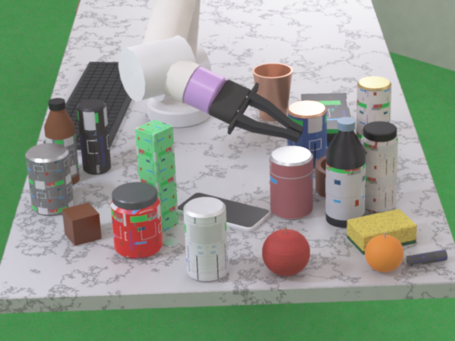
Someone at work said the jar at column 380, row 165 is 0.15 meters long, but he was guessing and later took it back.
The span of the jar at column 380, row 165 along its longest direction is 0.16 meters.
